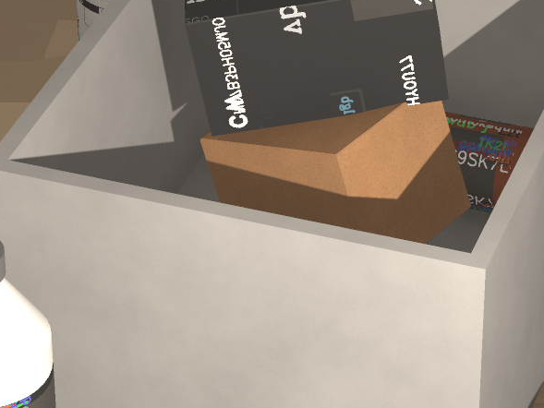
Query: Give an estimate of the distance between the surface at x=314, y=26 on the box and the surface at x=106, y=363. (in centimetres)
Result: They're about 21 cm apart.
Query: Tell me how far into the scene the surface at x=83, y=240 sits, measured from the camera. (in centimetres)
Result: It's roughly 142 cm from the lens.
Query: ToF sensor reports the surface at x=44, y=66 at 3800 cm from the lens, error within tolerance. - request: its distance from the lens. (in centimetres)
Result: 3800 cm can't be right. It looks like about 181 cm.
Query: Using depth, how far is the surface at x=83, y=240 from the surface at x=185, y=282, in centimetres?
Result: I get 6 cm.
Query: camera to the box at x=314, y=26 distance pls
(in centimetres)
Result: That's 151 cm.
